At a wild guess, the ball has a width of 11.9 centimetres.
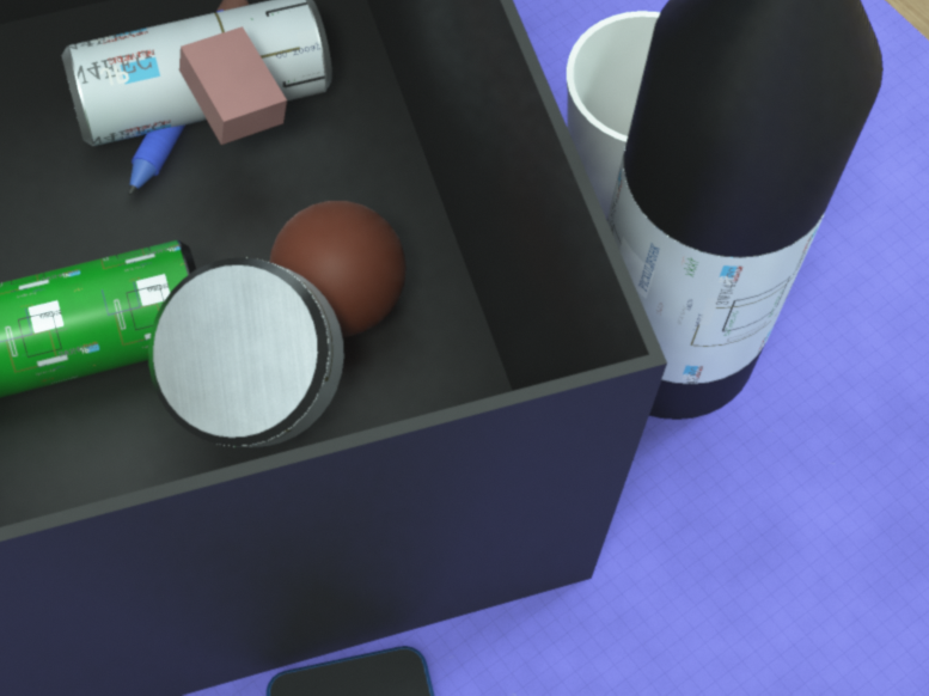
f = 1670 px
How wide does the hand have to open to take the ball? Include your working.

Distance ≈ 79.9 cm
Edges: (299, 213), (392, 307)
Size in pixels = √((392 - 299)² + (307 - 213)²) = 132 px
Real size = distance · size in pixels / focal length = 79.9 · 132 / 1670 = 6.3 cm
